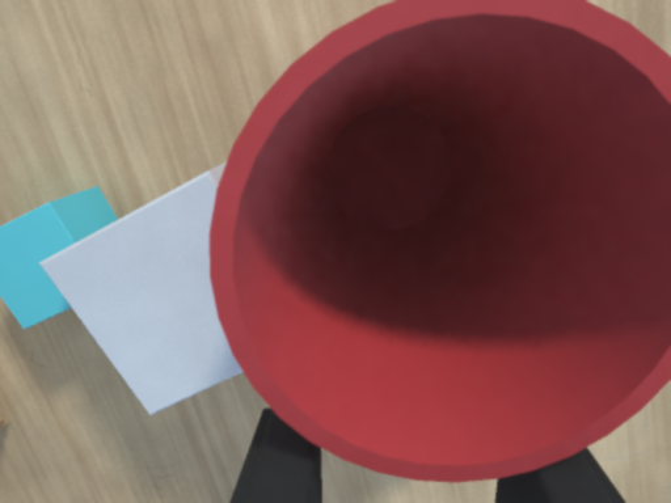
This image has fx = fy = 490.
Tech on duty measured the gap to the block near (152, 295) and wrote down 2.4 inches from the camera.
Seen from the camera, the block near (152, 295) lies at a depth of 2.4 inches.
